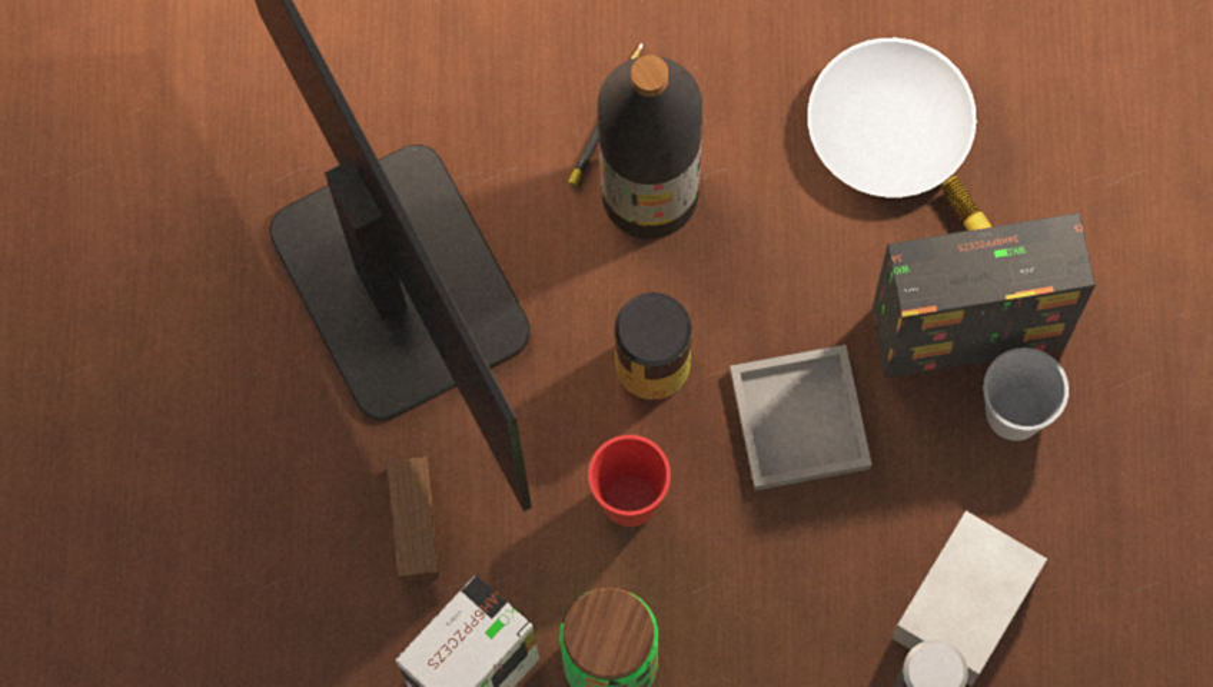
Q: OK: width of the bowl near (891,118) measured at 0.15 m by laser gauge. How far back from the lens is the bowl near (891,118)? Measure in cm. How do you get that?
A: Physical size = 15.0 cm (as stated)
Endpoints: (808, 117), (974, 117)
Size in pixels = 974 - 808 = 166 px
Focal length ≈ 3120 px
Depth = focal length · physical size / size in pixels = 3120 · 15.0 / 166 = 281.9 cm
